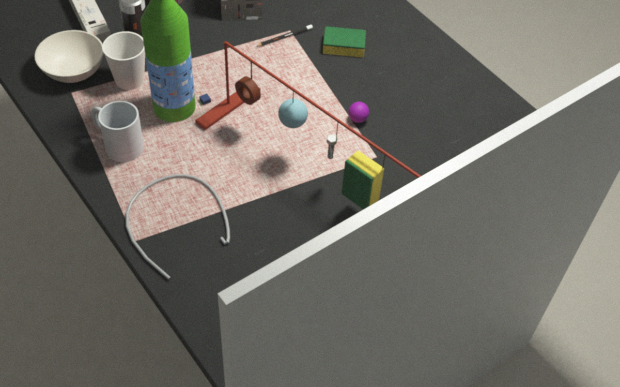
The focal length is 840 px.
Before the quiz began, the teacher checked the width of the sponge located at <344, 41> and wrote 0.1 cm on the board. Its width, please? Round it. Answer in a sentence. 0.1 cm can't be right. It looks like about 0.1 m.
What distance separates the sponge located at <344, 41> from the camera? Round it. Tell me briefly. Somewhere near 1.9 m.
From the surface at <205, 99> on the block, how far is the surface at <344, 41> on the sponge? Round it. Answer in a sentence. It comes to 0.3 m.
